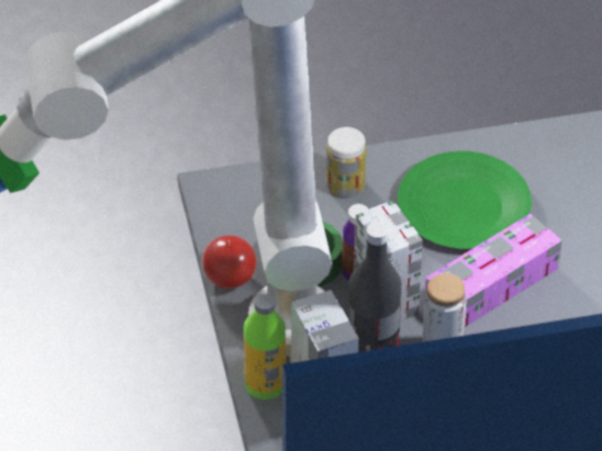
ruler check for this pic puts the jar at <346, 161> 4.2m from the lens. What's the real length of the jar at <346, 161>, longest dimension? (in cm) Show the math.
Distance = 420.0 cm (from the question)
Opposite edges: (346, 127), (346, 195)
Span in pixels = 195 - 127 = 68 px
Focal length ≈ 2790 px
Actual span = distance * span in pixels / focal length = 420.0 * 68 / 2790 = 10.2 cm
